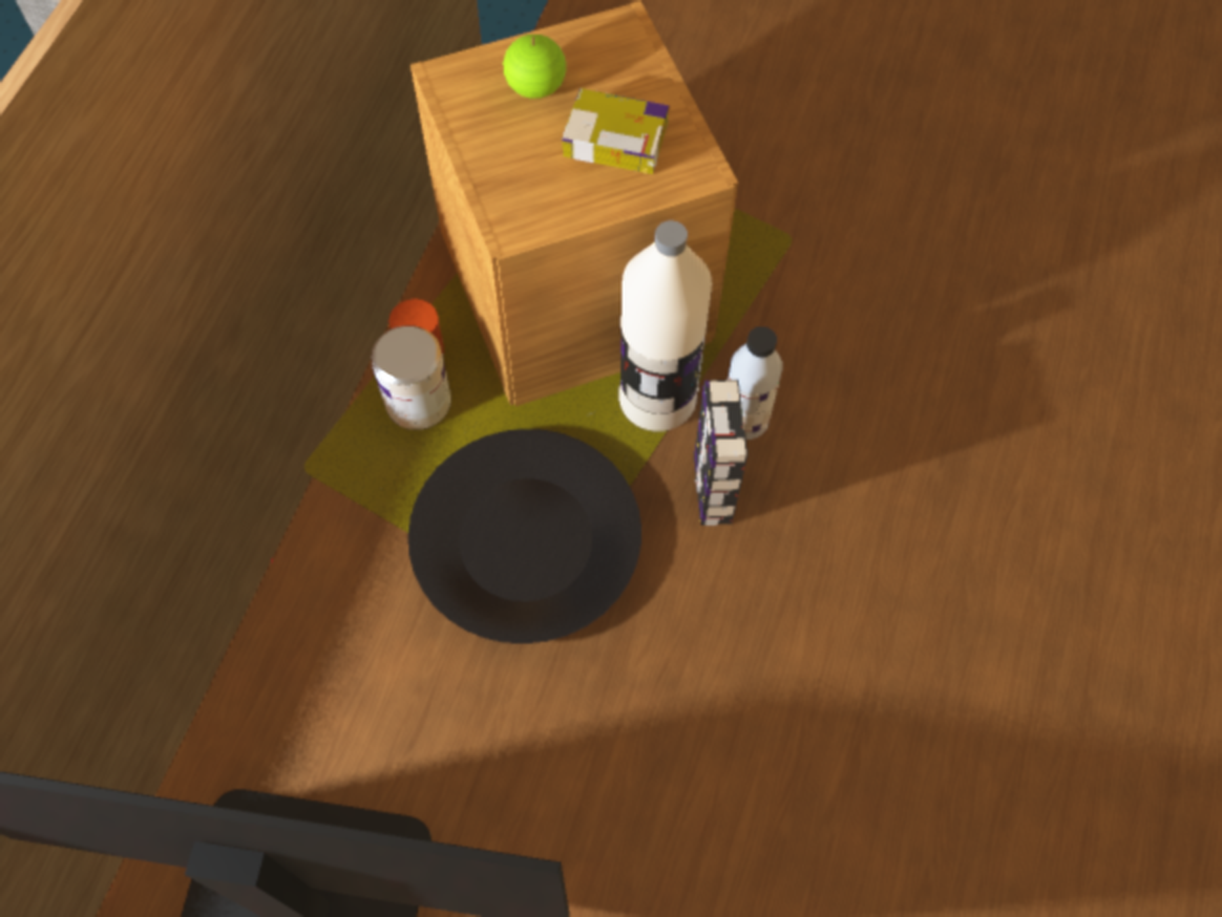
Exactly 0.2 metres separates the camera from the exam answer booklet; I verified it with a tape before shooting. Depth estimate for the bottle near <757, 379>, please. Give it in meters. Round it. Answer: Approx. 1.3 metres.
